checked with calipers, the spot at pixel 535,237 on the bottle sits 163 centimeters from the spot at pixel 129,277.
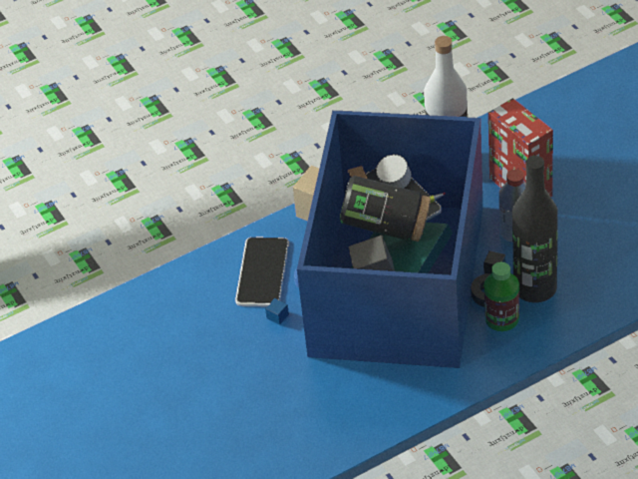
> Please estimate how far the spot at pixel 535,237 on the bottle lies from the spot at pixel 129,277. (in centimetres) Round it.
163 centimeters
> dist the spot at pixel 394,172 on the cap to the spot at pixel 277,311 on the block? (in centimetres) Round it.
31 centimeters
